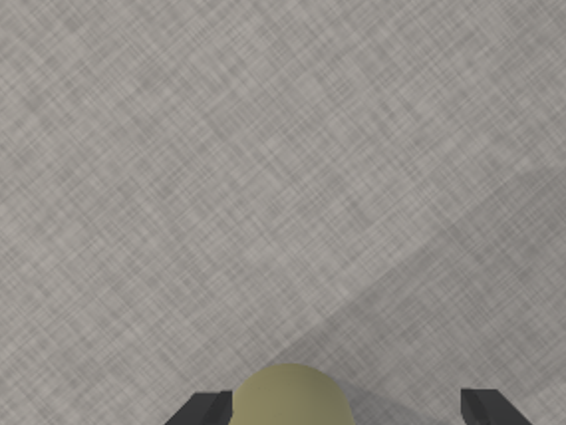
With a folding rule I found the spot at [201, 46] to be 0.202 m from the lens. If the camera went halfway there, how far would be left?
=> 0.101 m.
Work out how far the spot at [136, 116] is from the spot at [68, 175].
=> Roughly 0.03 m.
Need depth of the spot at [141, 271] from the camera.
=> Roughly 0.212 m.
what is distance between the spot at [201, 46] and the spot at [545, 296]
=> Roughly 0.141 m.
